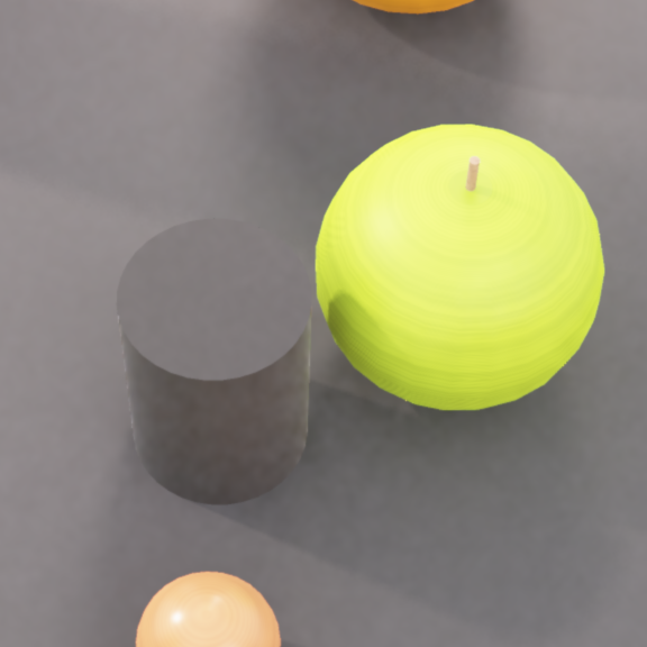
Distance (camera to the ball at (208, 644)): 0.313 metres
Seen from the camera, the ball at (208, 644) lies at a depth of 0.313 metres.
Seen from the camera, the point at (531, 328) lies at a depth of 0.335 metres.
